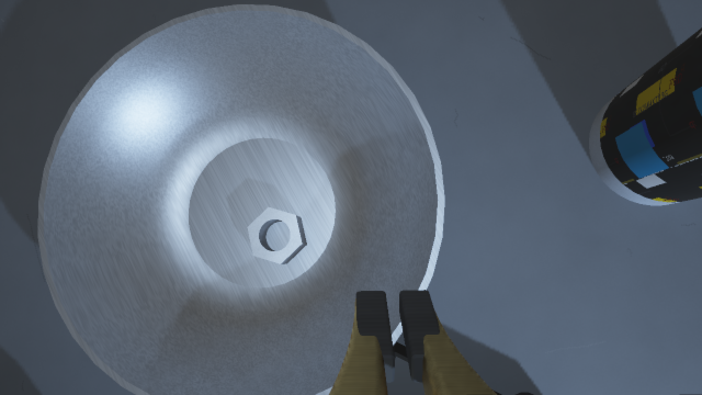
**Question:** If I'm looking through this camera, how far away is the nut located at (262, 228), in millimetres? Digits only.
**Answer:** 257

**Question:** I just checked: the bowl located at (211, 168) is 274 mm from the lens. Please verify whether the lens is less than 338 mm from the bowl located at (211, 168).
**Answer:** Yes

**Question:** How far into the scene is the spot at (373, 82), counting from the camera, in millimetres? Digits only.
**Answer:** 236

